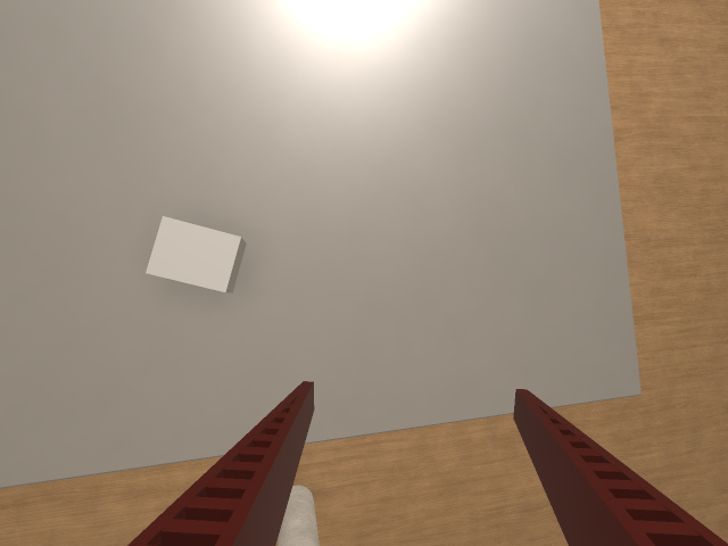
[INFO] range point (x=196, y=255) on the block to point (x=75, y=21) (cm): 28.2
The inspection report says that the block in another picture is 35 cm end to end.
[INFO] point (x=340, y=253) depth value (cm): 47.1
